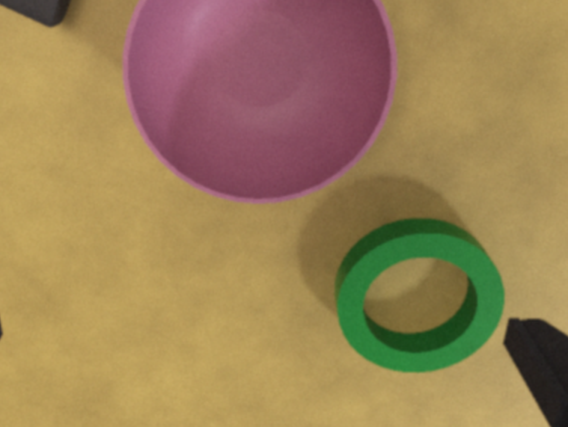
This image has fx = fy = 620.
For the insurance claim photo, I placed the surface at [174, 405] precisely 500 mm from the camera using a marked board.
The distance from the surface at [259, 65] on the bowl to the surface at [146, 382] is 266 mm.
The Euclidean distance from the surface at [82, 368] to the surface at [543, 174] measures 366 mm.
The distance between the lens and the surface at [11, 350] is 477 mm.
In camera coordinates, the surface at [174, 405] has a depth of 500 mm.
